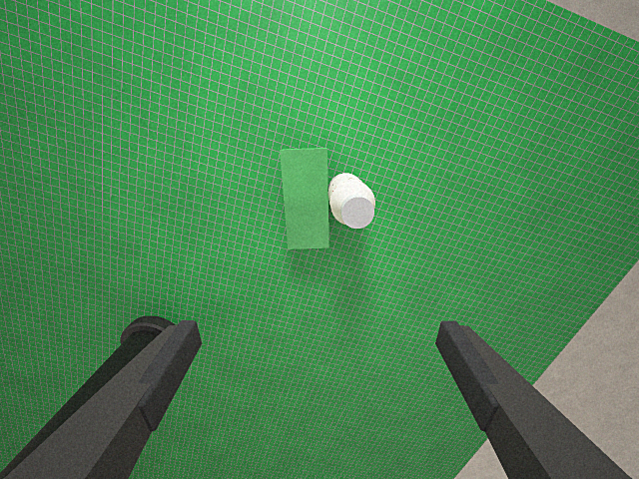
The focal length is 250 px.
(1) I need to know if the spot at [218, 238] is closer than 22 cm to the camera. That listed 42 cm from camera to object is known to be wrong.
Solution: No.
